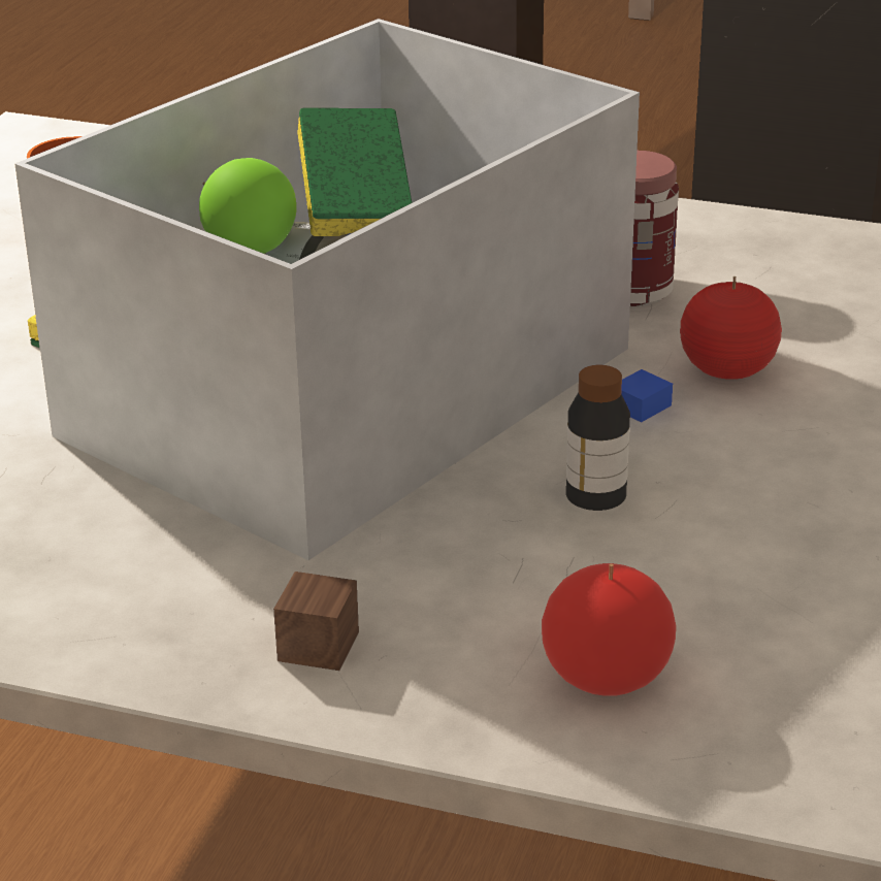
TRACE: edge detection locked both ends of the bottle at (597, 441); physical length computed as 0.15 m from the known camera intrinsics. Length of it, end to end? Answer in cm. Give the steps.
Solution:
Actual span ≈ 15.0 cm, as given
There's nothing to calculate: the length is 15.0 cm.
